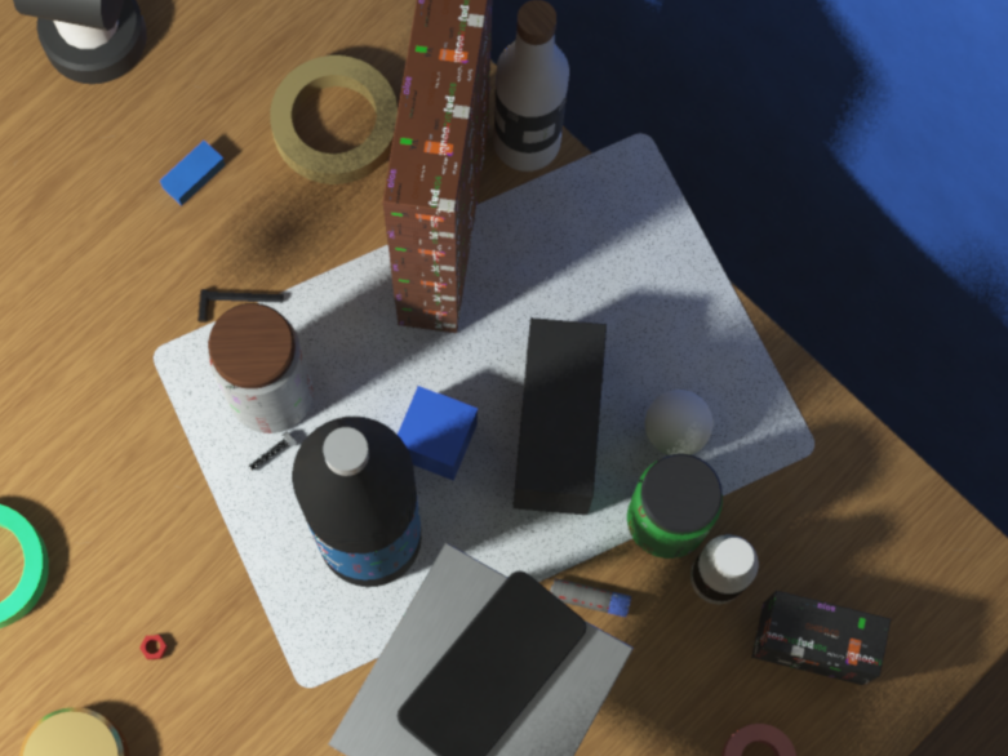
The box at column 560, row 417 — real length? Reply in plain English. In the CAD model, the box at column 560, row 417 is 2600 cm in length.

That 2600 cm doesn't fit this picture. I'd estimate 16 cm.

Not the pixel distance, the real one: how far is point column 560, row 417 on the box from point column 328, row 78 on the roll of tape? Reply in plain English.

The distance is about 39 cm.

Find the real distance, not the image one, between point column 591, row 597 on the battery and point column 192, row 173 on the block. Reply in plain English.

51 cm

